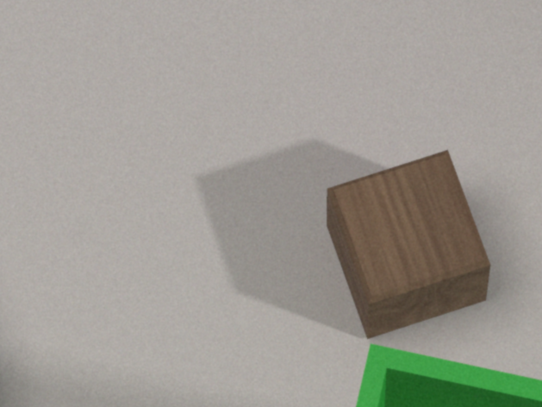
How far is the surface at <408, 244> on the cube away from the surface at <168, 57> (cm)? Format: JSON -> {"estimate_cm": 9.3}
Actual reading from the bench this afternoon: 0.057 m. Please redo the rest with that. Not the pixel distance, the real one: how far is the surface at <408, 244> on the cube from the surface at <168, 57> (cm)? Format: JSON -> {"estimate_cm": 5.7}
